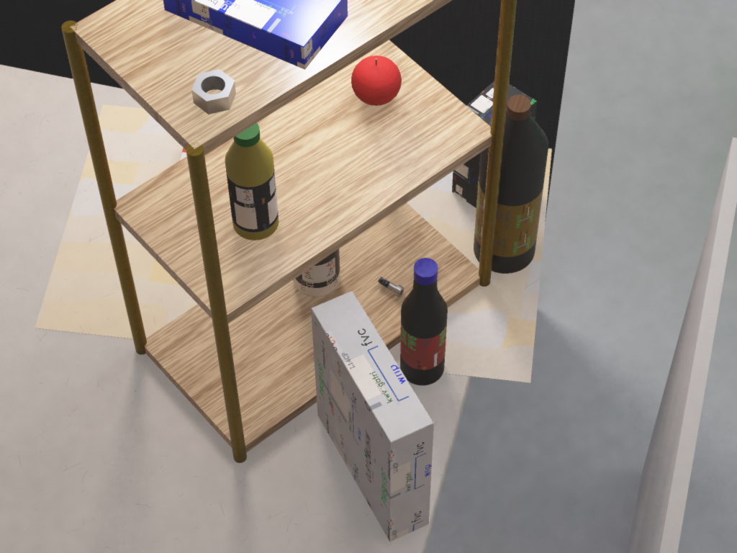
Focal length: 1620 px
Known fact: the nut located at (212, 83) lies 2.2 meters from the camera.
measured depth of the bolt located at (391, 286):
3 meters
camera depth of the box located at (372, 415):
2.5 meters
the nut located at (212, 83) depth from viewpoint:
2.2 meters
